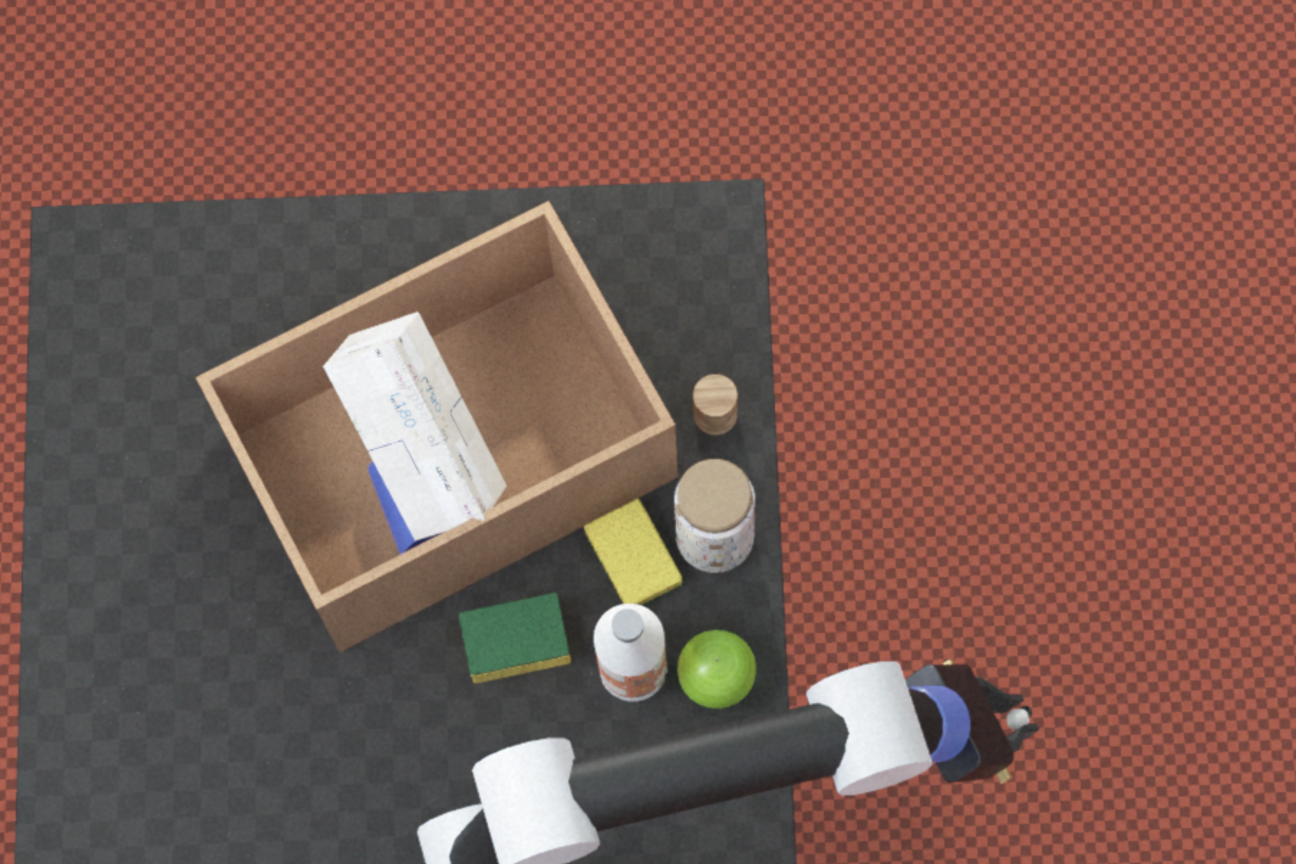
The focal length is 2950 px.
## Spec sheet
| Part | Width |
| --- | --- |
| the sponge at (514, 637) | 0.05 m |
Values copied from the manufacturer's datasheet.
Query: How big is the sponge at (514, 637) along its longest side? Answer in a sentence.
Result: The overall length of the sponge at (514, 637) works out to 0.07 m.
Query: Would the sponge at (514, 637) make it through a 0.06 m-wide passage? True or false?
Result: true
